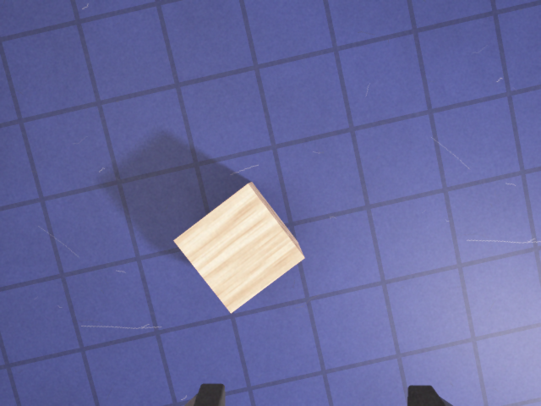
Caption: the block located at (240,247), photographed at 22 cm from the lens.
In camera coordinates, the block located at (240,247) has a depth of 22 cm.
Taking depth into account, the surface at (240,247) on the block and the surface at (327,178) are 8.7 cm apart.
